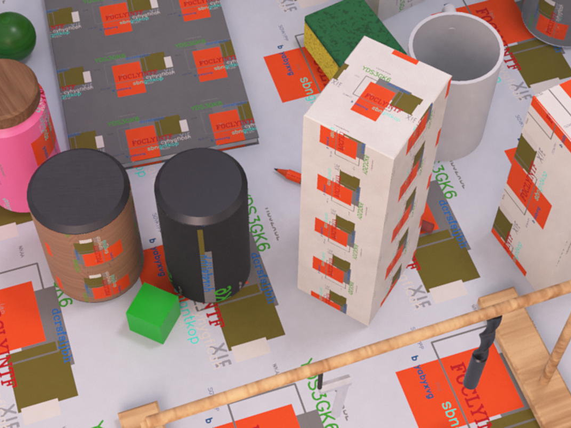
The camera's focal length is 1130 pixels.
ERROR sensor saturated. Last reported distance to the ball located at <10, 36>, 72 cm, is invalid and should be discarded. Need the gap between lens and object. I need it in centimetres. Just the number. 97.2
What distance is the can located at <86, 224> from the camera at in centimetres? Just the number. 78.6
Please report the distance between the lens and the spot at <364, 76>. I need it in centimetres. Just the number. 71.4
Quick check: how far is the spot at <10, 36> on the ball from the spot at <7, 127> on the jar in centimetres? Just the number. 17.6
